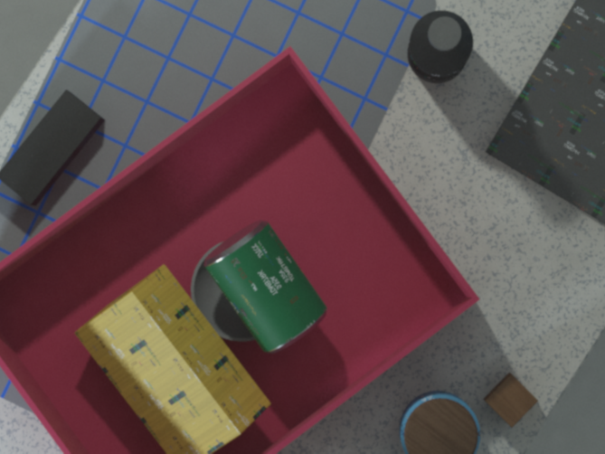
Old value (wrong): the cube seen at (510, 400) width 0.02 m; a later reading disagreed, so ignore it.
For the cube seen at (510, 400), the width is 0.04 m.
